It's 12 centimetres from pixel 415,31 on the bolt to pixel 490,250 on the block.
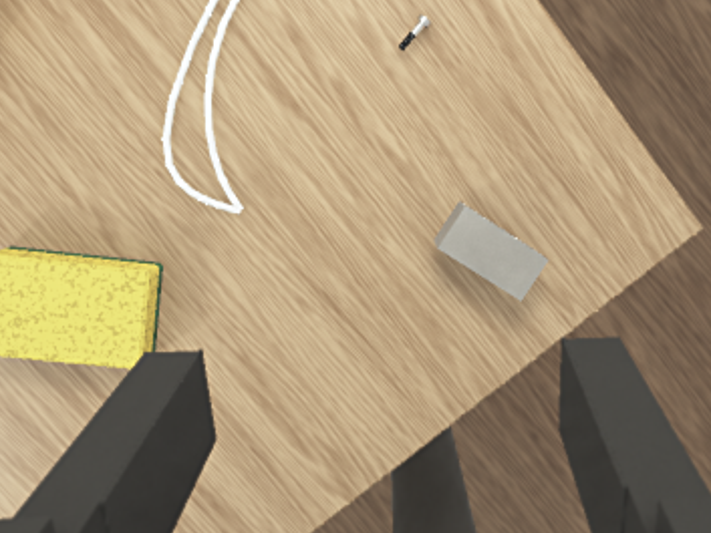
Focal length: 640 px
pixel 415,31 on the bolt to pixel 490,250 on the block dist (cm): 12
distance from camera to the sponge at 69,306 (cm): 33.9
